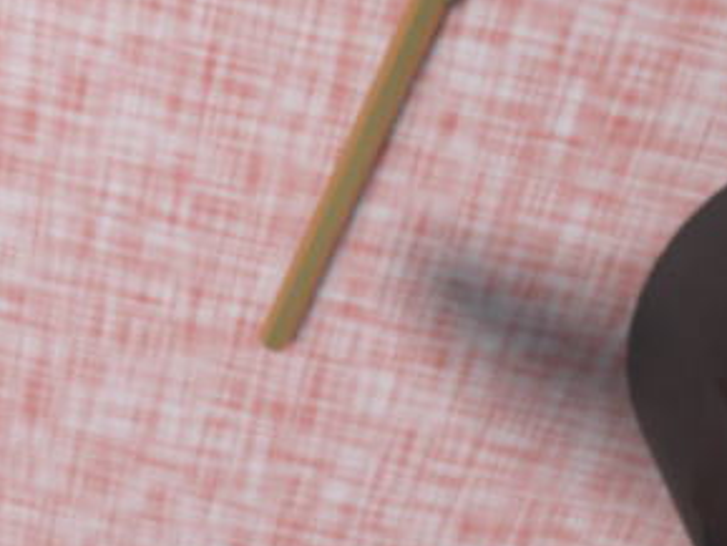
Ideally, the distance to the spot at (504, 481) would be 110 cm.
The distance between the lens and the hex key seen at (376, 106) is 17 cm.
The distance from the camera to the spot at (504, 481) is 21 cm.
